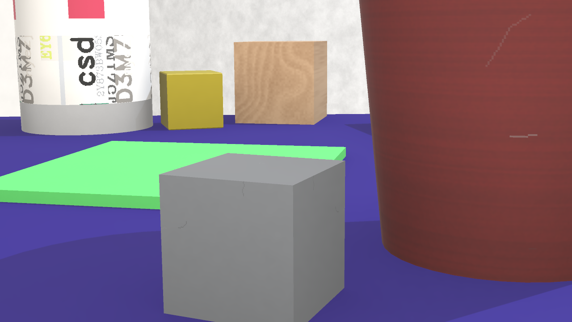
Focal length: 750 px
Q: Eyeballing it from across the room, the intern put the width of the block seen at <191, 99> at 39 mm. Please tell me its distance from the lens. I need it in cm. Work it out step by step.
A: Real size ≈ 3.4 cm
Edge pixels: (160, 100), (222, 99)
Size in pixels = √((222 − 160)² + (100 − 99)²) = 62 px
Distance from the camera = focal length × real size / size in pixels = 750 × 3.4 / 62 = 41.1 cm
